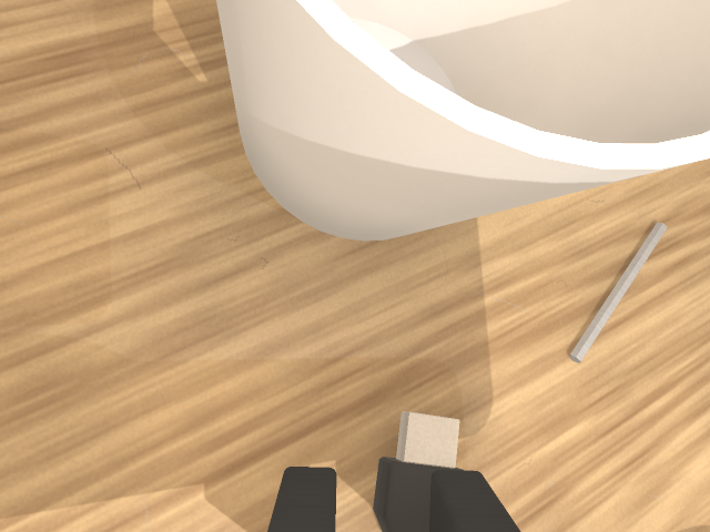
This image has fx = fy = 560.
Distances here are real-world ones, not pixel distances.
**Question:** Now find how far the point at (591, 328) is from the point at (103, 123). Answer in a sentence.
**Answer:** Measured in 3D, the distance from the point at (103, 123) to the point at (591, 328) is 13.5 cm.

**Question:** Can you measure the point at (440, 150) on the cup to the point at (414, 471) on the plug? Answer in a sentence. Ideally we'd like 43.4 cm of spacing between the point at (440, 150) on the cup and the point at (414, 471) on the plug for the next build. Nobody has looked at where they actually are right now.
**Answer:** Between the point at (440, 150) on the cup and the point at (414, 471) on the plug, the distance is 8.3 cm.

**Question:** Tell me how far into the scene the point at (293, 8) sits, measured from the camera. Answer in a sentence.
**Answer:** The distance between the lens and the point at (293, 8) is 5.5 cm.

